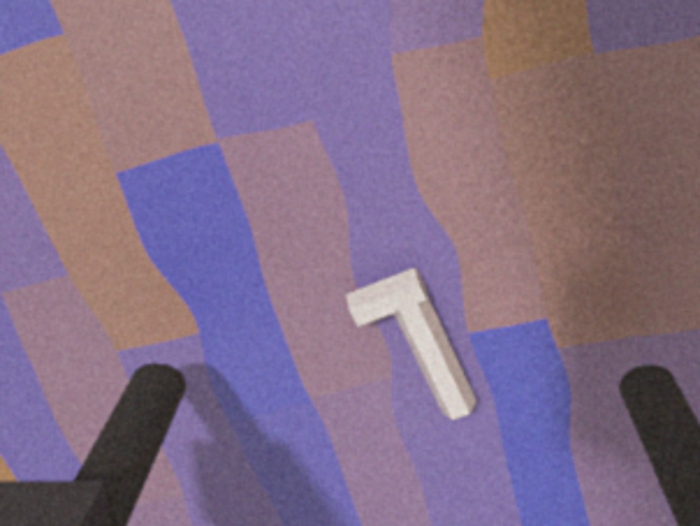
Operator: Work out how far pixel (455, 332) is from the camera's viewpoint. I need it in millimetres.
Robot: Approximately 163 mm.
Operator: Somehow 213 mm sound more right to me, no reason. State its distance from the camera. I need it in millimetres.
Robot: Approximately 163 mm.
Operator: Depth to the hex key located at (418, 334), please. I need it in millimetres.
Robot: Approximately 156 mm.
